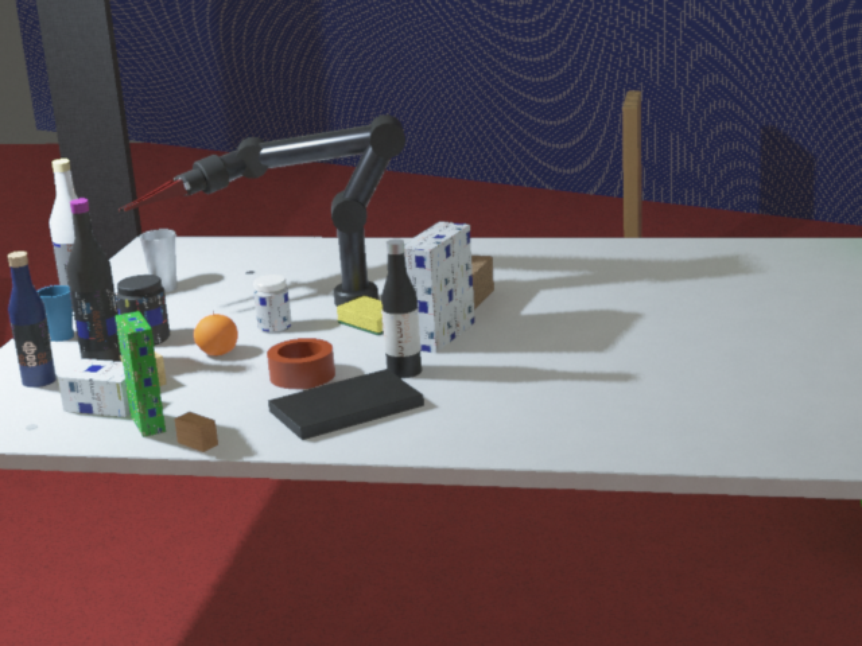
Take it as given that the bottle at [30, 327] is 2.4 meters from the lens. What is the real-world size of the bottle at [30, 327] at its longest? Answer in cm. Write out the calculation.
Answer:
Depth ~ 240.0 cm, as given
Edge pixels: (16, 252), (40, 387)
Span in pixels = sqrt((40 - 16)**2 + (387 - 252)**2) = 137 px
Focal length ~ 1410 px
Real span = depth * span in pixels / focal length = 240.0 * 137 / 1410 = 23.3 cm
